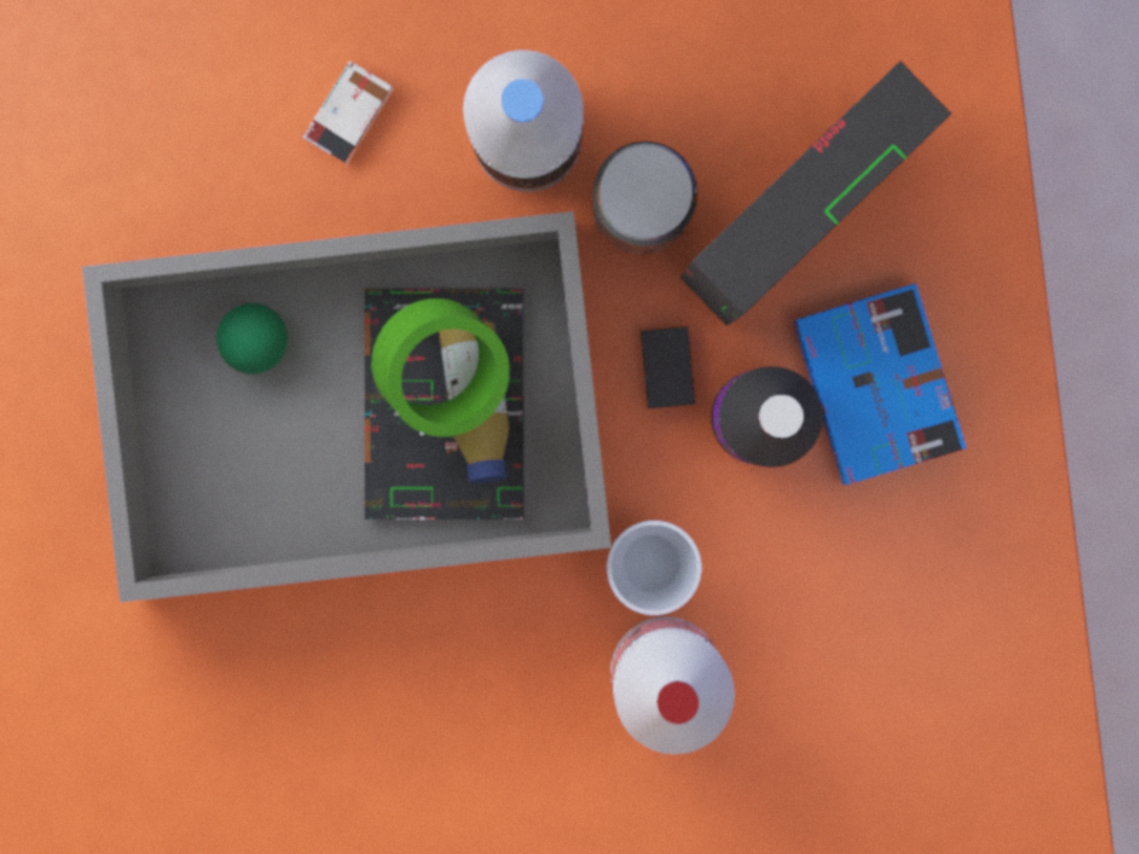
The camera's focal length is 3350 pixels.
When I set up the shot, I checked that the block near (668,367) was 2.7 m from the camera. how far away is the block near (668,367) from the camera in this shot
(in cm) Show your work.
Depth = 270.0 cm (your figure)
Answer: 270.0 cm
